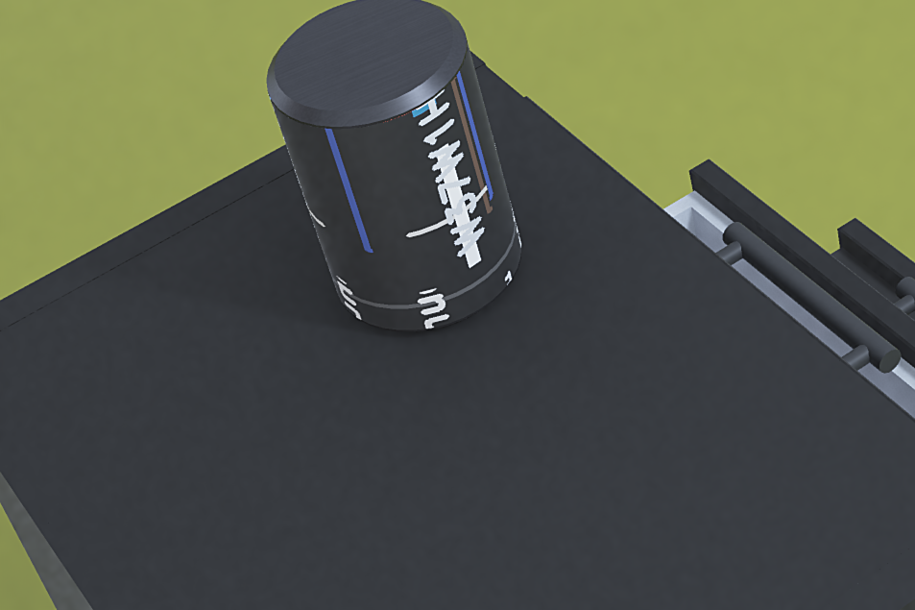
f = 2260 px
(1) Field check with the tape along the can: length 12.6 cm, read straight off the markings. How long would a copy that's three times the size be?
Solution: 37.8 cm
